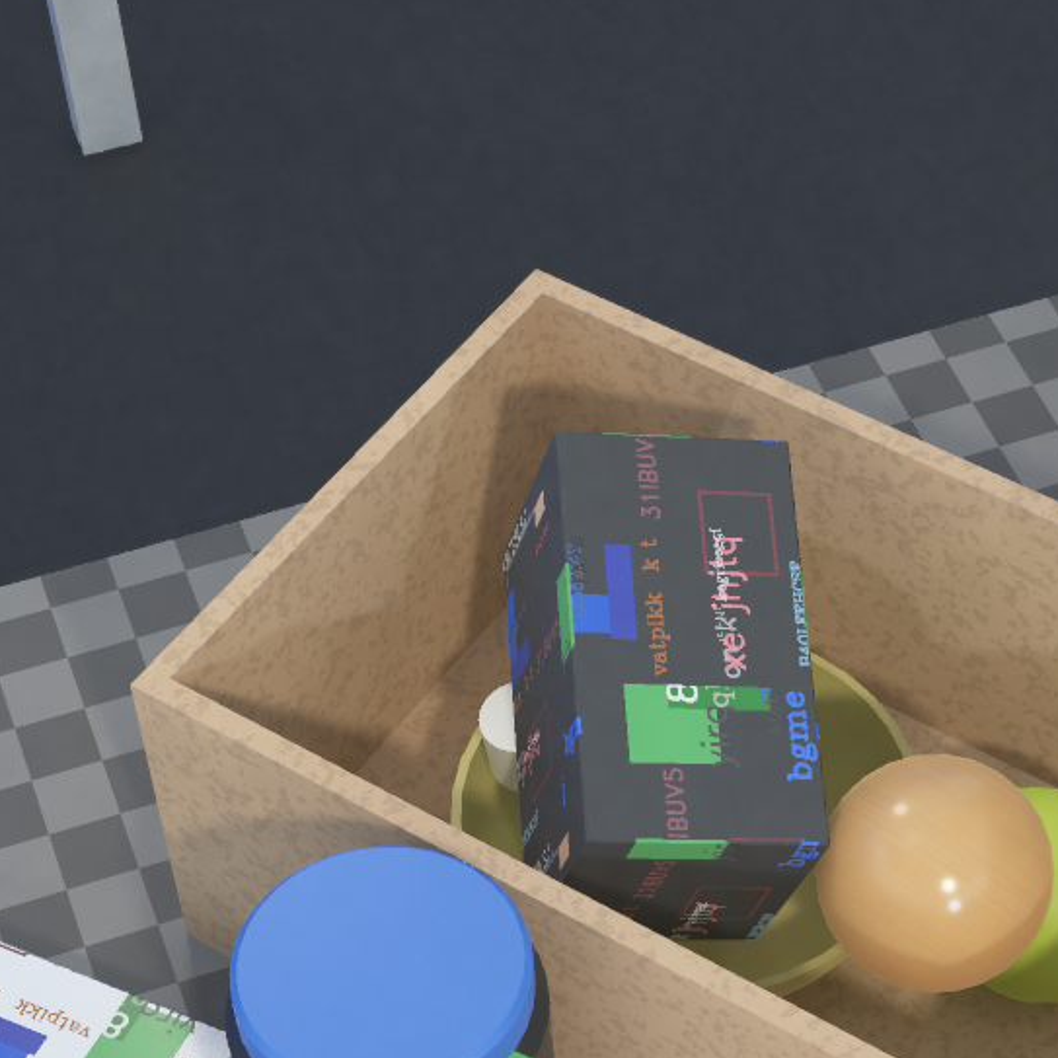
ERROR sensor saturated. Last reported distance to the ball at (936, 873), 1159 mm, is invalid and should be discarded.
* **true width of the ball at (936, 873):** 63 mm
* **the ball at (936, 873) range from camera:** 874 mm
